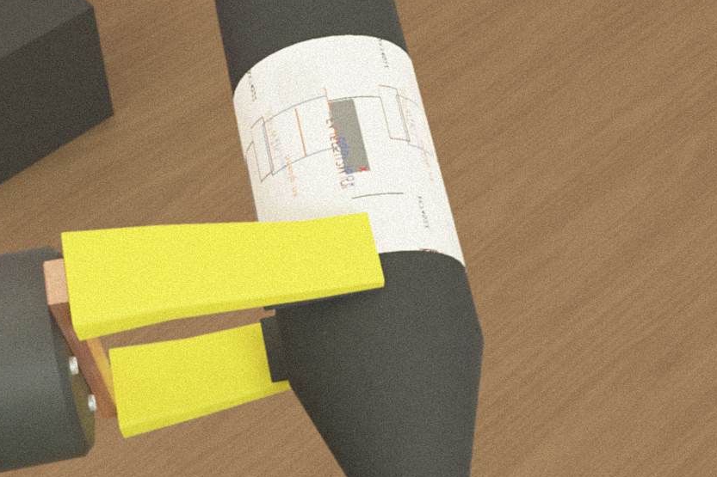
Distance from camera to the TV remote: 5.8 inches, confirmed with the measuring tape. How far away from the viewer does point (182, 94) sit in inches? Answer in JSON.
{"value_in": 81.3}

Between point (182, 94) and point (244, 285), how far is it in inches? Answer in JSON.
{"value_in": 68.1}

